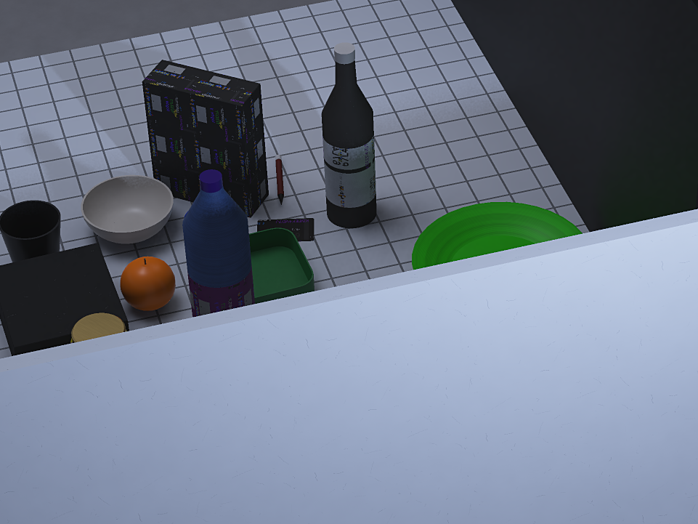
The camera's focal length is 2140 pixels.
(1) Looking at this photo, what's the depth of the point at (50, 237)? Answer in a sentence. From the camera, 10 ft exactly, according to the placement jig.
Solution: The range from the camera to the point at (50, 237) is 10 ft.
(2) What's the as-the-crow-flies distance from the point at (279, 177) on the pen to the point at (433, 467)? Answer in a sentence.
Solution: The Euclidean distance from the point at (279, 177) on the pen to the point at (433, 467) measures 3.3 ft.
